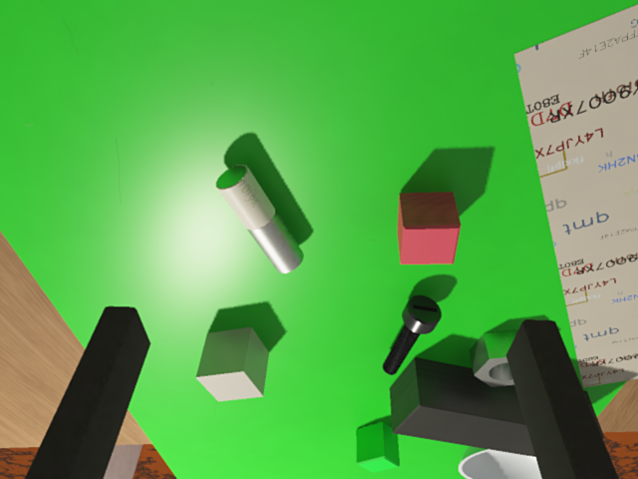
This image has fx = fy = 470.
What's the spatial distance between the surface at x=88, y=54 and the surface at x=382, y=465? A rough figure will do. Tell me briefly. Looks like 39 centimeters.
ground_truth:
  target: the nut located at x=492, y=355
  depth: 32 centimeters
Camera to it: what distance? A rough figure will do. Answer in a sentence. You said it's 32 centimeters.
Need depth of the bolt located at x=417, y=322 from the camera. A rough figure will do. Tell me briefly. Depth: 29 centimeters.
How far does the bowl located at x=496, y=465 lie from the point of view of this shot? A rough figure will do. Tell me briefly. 47 centimeters.
